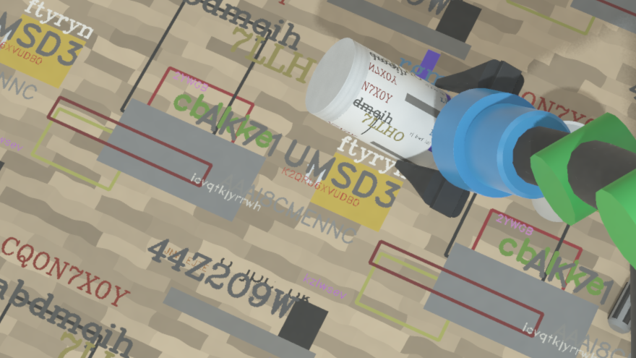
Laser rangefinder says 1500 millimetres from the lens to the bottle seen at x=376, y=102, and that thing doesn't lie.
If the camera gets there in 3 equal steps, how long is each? 500 millimetres
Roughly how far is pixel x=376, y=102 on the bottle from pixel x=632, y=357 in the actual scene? 376 millimetres
